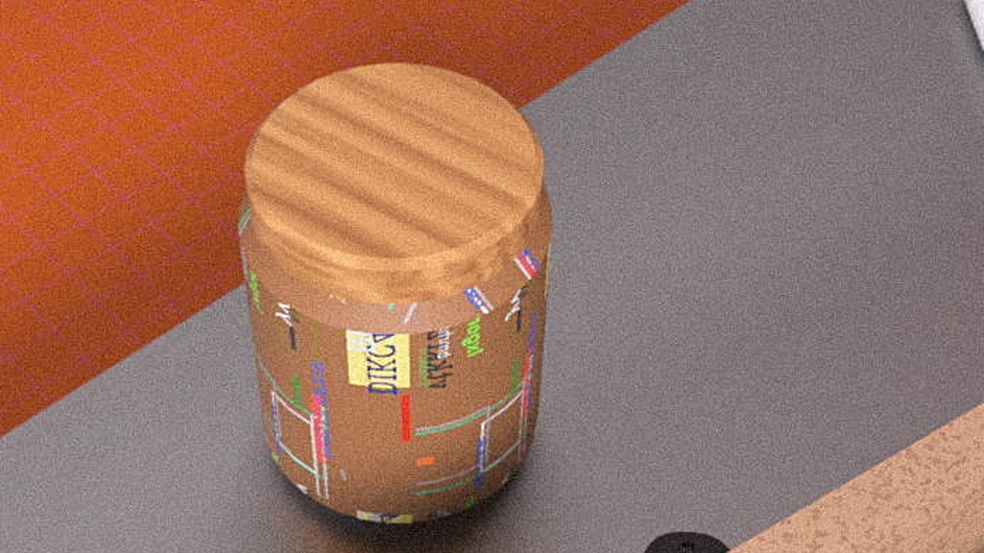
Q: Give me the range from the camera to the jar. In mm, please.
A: 360 mm
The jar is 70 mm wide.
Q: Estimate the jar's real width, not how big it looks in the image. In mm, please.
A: 70 mm
